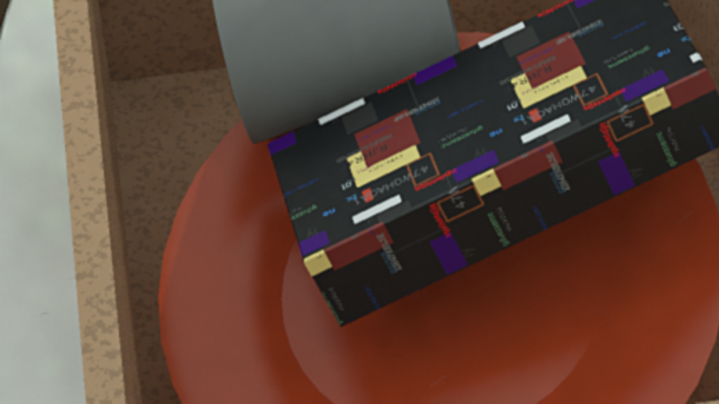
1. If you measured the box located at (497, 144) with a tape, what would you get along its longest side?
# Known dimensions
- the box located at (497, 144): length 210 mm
210 mm.
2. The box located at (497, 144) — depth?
Approx. 1328 mm.
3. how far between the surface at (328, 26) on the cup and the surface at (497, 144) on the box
Approx. 113 mm.
